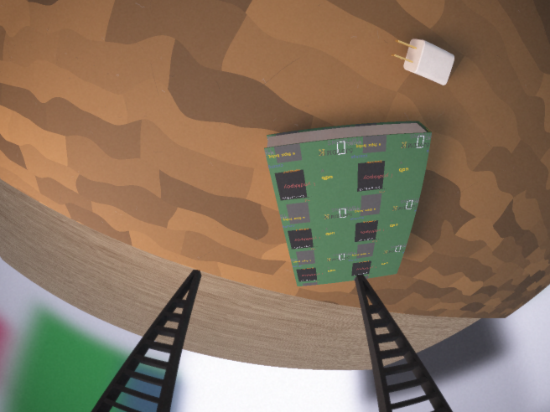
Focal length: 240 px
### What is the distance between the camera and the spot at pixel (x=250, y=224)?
Its depth is about 0.292 m.

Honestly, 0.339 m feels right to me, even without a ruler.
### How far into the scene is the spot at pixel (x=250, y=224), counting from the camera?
That's 0.292 m.

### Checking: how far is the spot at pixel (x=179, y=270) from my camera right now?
1.753 m or so.

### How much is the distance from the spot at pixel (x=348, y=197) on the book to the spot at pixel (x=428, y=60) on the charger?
It comes to 0.145 m.

